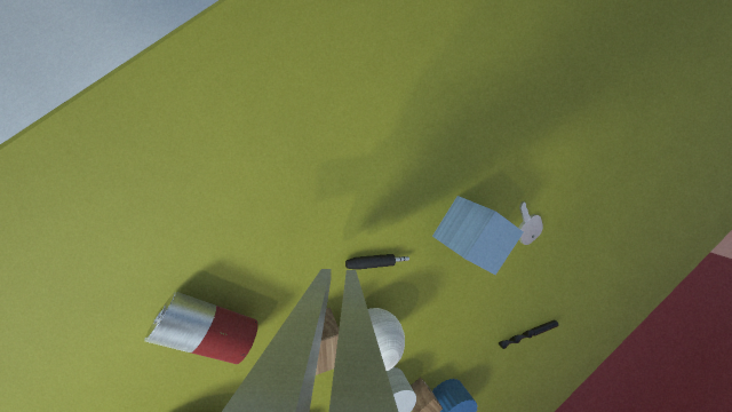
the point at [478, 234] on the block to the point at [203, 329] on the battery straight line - 17.5 centimeters
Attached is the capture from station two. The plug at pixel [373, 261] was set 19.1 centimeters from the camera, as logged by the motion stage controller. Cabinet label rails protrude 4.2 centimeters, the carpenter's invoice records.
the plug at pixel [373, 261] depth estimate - 19.1 centimeters
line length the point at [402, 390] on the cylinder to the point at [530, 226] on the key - 18.8 centimeters
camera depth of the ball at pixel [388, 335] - 18 centimeters
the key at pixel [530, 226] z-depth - 25.3 centimeters
